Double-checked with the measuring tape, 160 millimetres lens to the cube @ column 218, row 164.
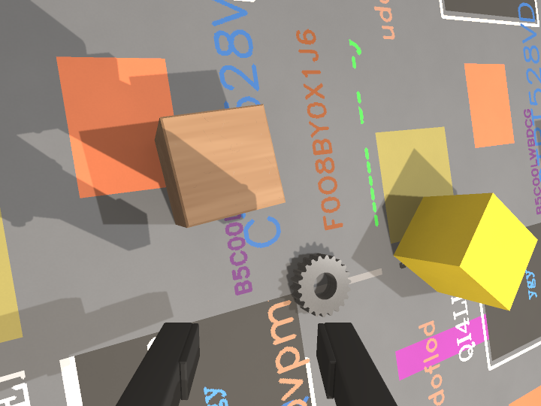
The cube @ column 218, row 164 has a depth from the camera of 160 millimetres.
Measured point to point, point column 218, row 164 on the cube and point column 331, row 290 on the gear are 131 millimetres apart.
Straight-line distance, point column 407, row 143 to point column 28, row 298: 284 millimetres.
